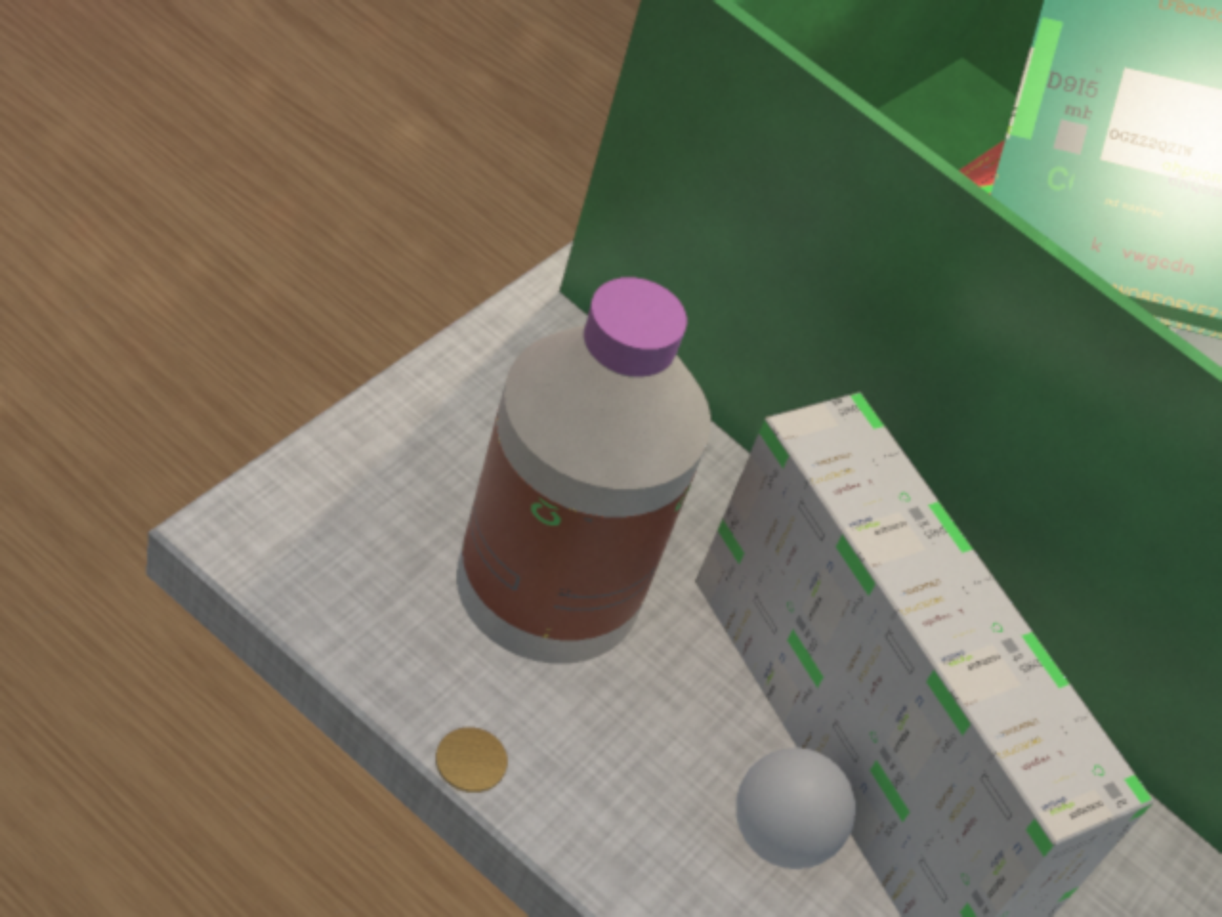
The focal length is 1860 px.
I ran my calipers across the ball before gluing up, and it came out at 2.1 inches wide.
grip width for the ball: 2.1 inches
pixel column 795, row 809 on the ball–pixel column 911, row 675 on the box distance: 3.2 inches
